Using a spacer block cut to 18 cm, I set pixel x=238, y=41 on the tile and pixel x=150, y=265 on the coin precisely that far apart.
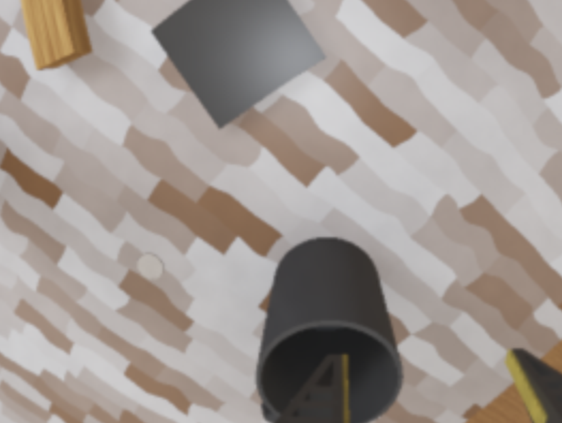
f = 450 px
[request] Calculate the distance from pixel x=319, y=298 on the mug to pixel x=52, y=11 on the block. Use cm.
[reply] 25.8
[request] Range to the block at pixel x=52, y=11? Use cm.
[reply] 26
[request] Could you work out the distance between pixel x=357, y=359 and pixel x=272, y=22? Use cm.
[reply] 23.5
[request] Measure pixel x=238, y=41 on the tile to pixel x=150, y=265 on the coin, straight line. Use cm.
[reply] 18
